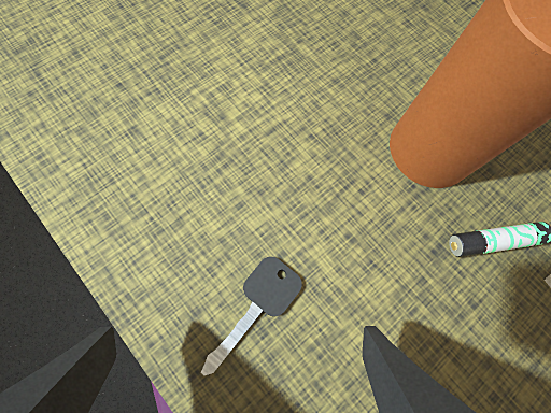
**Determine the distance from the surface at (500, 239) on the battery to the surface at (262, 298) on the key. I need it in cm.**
10.8cm.

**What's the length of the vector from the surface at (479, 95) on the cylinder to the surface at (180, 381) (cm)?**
15cm.

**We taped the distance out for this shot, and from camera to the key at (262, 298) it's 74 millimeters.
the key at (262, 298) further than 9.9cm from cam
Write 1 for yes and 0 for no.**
0

